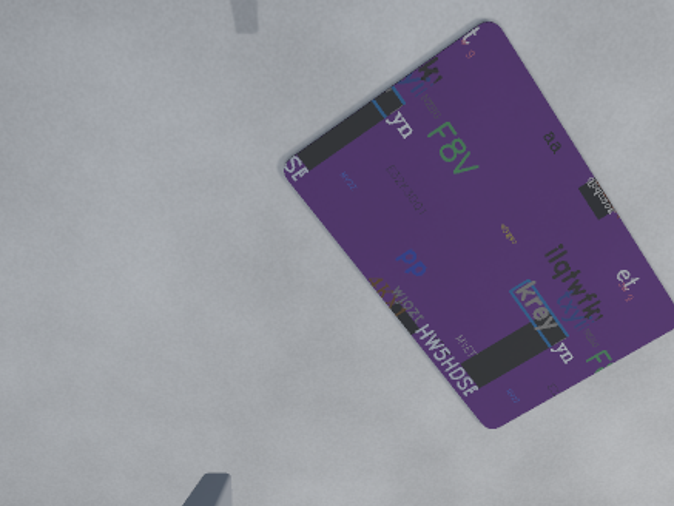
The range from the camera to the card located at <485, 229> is 17.7 cm.
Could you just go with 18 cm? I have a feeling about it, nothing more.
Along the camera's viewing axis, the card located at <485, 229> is 17.7 cm out.
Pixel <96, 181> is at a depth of 17.4 cm.
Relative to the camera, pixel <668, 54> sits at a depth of 16.1 cm.
